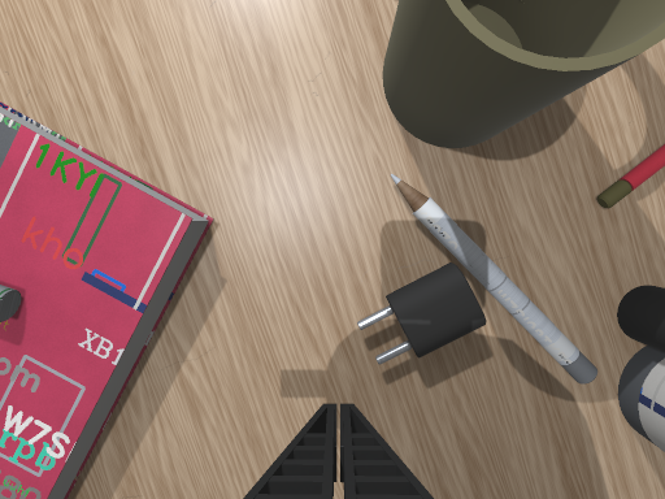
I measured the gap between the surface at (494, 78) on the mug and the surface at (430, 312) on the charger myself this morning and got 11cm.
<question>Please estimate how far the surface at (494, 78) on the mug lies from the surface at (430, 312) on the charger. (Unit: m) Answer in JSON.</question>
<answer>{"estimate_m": 0.11}</answer>
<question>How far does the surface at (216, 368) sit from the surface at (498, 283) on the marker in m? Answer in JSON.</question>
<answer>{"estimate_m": 0.151}</answer>
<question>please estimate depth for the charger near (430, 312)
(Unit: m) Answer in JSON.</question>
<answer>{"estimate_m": 0.196}</answer>
